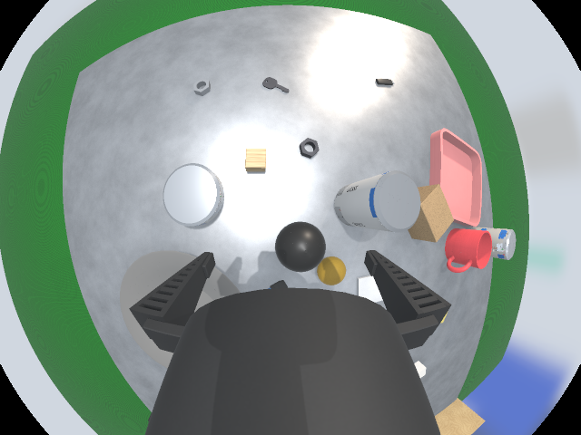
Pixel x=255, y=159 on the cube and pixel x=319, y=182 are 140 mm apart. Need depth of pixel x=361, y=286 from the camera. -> 426 mm.
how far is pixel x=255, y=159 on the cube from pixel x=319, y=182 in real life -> The answer is 140 mm.
